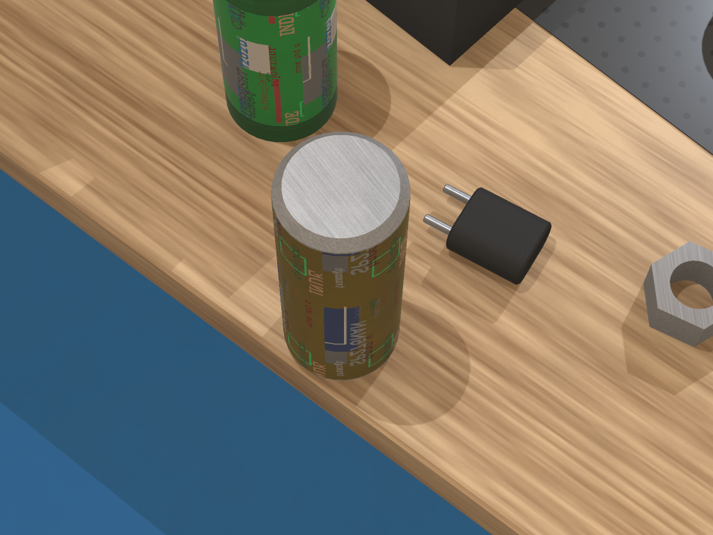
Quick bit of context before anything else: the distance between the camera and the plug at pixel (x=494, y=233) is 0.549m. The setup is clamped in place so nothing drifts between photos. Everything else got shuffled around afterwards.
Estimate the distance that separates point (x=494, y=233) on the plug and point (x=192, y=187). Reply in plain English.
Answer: Straight line: 0.121m.
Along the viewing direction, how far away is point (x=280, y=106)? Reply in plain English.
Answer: That's 0.562m.
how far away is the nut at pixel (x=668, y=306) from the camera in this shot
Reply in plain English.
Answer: The depth is 0.536m.
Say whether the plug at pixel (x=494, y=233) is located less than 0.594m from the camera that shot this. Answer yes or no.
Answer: Yes.
